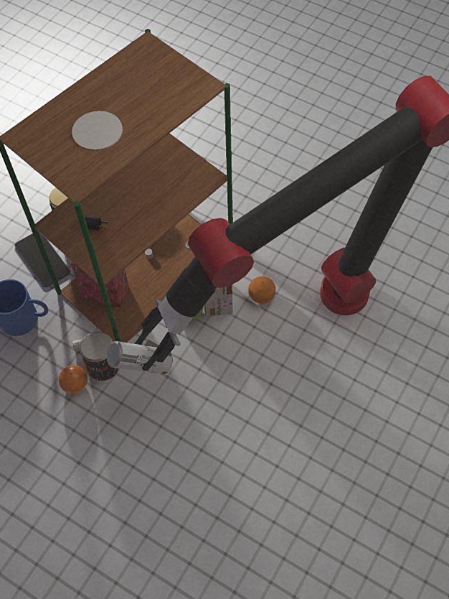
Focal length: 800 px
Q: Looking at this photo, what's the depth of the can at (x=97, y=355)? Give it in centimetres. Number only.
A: 176
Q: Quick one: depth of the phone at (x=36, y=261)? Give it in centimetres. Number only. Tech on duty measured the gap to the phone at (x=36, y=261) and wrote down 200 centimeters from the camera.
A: 200
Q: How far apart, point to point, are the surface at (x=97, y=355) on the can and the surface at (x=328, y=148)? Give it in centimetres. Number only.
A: 87
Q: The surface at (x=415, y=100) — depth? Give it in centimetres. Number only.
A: 144
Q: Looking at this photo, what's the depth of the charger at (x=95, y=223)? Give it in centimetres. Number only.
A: 168
